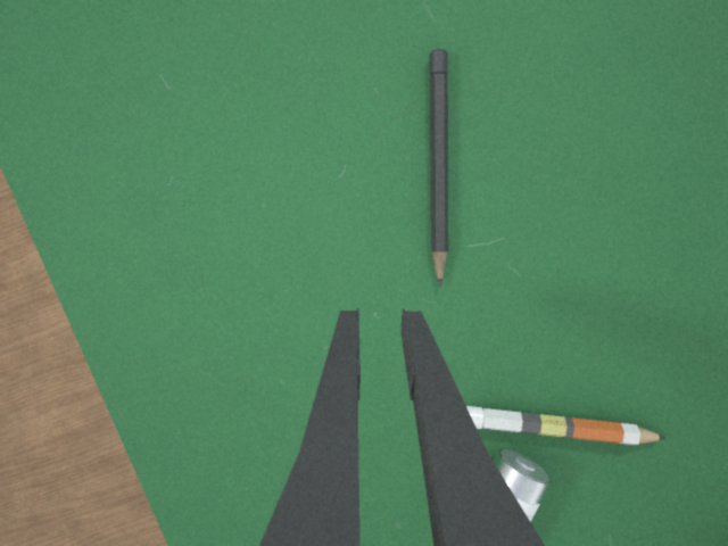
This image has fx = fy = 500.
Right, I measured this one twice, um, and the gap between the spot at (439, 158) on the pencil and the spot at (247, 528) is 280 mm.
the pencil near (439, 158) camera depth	297 mm
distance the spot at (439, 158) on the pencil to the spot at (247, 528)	280 mm
